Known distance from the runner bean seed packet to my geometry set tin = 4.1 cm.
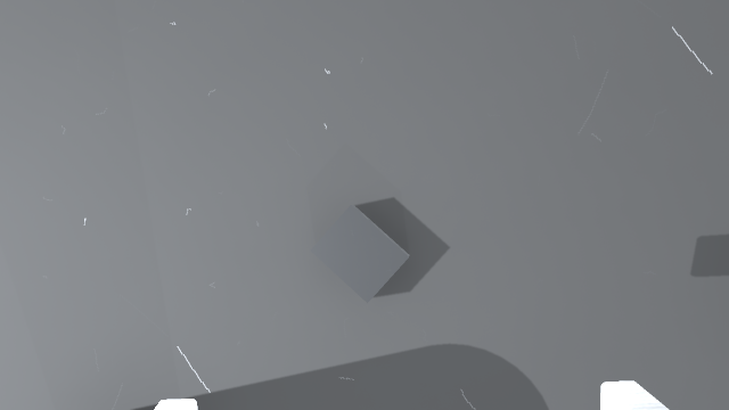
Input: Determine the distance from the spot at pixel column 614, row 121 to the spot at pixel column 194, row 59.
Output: 20.5 cm
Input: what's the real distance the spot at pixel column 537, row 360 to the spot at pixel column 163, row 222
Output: 19.3 cm
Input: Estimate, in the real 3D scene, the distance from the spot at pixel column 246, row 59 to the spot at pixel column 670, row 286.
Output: 22.7 cm
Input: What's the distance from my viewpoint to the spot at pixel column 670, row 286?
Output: 22.1 cm
